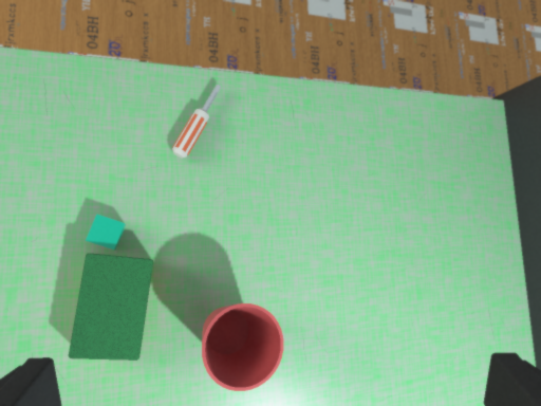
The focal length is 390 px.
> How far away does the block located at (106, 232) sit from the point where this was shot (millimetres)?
381
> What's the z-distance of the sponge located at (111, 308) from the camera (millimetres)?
359
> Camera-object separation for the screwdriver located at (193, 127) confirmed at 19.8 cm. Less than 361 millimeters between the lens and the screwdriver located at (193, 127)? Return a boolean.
true
